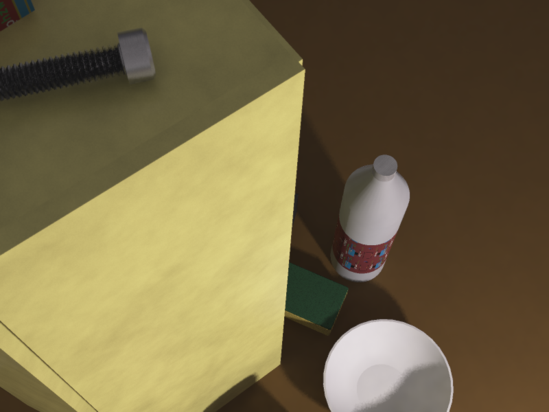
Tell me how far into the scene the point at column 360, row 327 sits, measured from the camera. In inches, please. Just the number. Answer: 44.4
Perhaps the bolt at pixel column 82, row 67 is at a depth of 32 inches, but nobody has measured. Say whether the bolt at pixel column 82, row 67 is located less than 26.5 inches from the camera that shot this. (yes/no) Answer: yes
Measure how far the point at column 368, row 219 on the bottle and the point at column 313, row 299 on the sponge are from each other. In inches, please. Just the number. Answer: 8.3
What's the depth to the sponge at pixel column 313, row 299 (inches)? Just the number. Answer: 45.7
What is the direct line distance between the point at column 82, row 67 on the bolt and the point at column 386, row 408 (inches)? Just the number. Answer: 32.7
